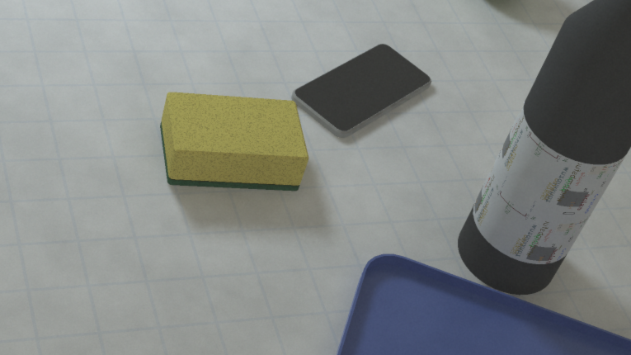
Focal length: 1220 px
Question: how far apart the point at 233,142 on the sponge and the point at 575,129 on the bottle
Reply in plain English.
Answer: 280 millimetres

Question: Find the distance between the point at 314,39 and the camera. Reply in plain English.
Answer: 1196 millimetres from the camera.

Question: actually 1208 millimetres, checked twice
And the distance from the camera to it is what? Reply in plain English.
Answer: From what you told me, 1208 millimetres.

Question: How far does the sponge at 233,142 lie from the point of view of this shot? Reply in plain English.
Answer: That's 1013 millimetres.

